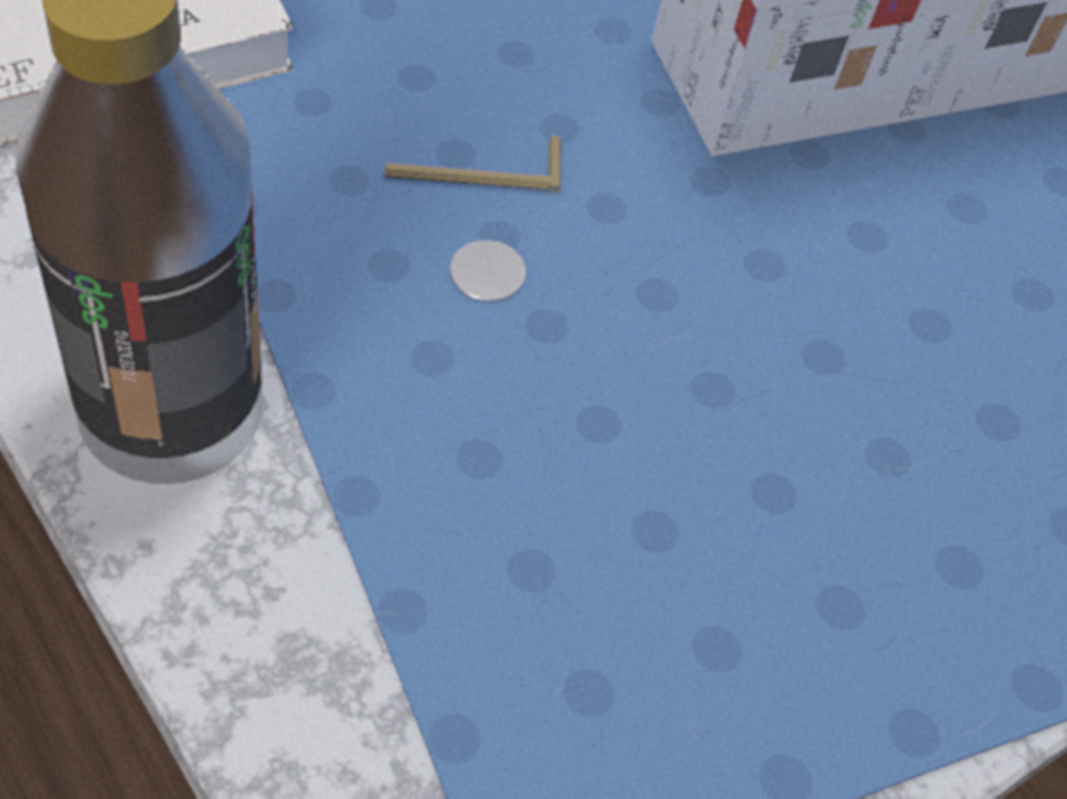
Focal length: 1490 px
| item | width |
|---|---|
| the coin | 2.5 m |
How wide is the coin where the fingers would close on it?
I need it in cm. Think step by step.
2.5 m can't be right, so I'll go by the picture.
Distance ≈ 49.4 cm
Opposite edges: (450, 271), (524, 271)
Span in the image = 524 − 450 = 74 px
Real span = distance × span in the image ÷ focal length = 49.4 × 74 ÷ 1490 = 2.5 cm
